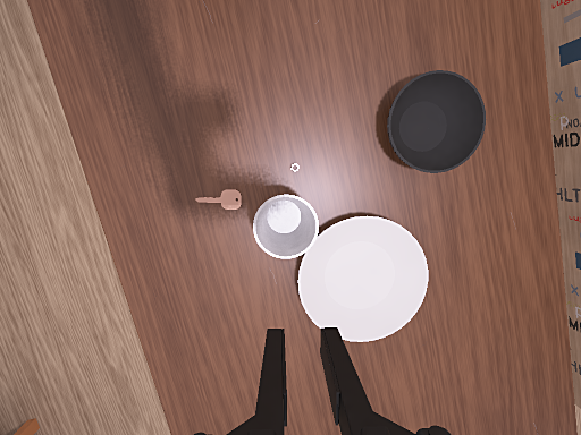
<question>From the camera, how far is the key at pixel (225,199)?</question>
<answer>41.8cm</answer>
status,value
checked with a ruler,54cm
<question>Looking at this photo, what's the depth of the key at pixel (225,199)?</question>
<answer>54cm</answer>
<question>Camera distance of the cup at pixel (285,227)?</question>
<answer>55.2cm</answer>
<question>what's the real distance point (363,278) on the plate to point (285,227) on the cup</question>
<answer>16.8cm</answer>
